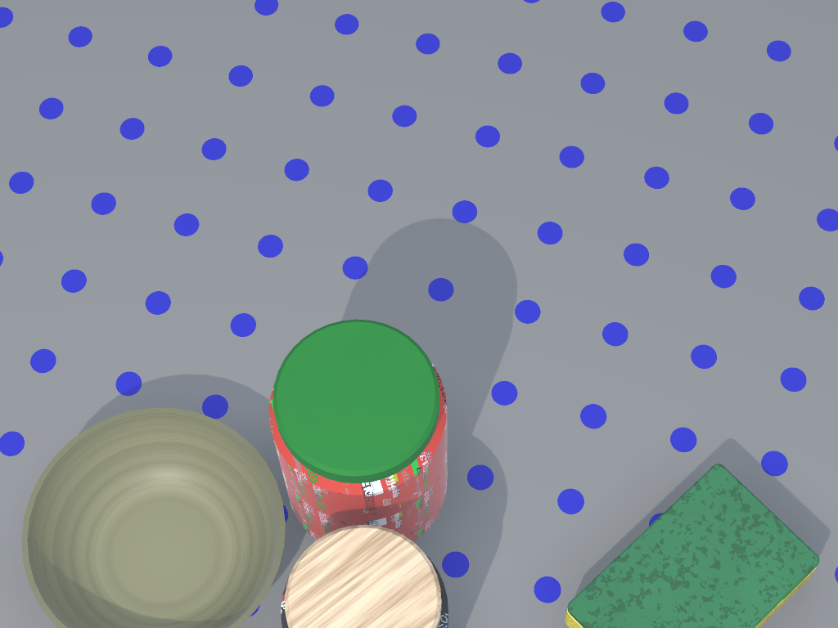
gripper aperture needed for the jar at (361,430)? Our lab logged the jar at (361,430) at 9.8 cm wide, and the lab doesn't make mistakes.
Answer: 9.8 cm
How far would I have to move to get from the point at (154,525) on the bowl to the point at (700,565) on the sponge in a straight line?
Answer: 33.6 cm
